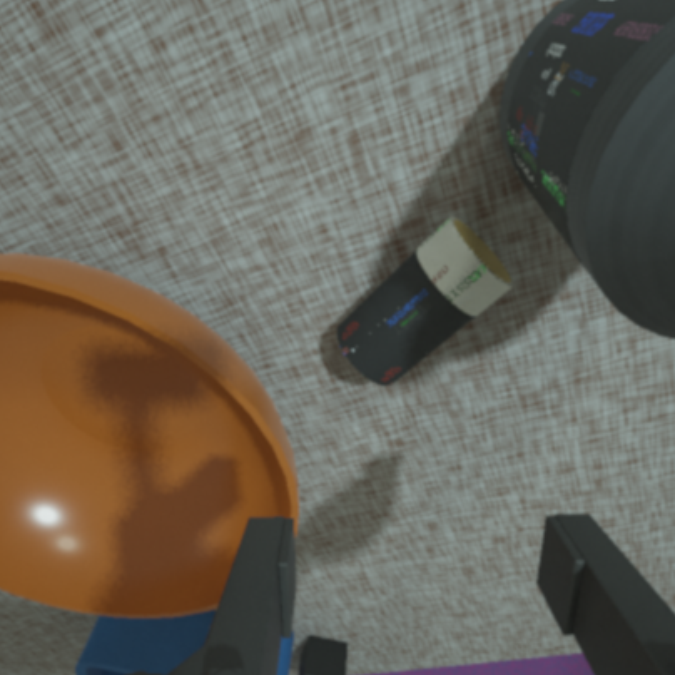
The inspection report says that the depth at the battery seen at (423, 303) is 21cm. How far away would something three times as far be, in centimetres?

That comes to 63 centimeters.

